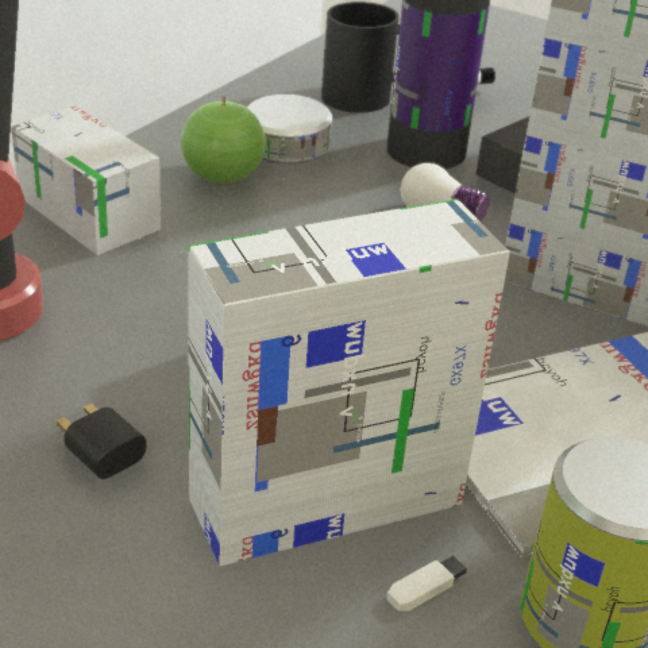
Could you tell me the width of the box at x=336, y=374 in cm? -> 17.2
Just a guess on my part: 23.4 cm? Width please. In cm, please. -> 17.2
